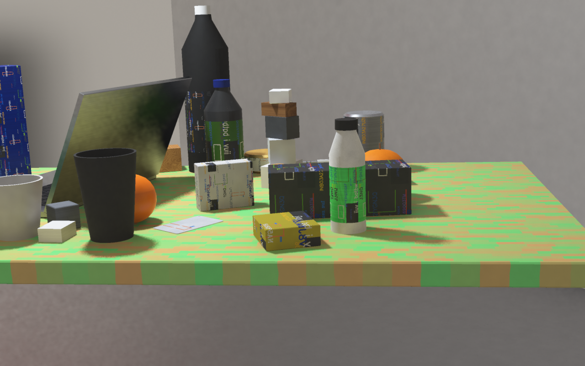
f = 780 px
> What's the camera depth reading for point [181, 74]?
610.4 centimeters
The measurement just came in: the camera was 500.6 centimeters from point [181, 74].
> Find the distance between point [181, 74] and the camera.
500.6 centimeters
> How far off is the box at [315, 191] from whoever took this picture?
89.8 centimeters
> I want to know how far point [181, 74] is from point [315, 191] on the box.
423.3 centimeters
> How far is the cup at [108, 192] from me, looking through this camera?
81.5 centimeters
